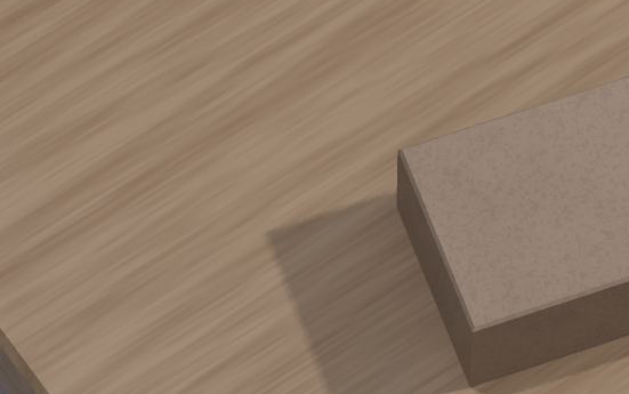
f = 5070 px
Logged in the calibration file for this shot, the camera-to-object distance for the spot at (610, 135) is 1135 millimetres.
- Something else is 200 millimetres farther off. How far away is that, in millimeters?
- 1335 millimetres
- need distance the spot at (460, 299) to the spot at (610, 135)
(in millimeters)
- roughly 53 millimetres
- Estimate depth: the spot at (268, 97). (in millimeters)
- roughly 1174 millimetres
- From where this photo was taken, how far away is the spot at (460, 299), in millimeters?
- roughly 1118 millimetres
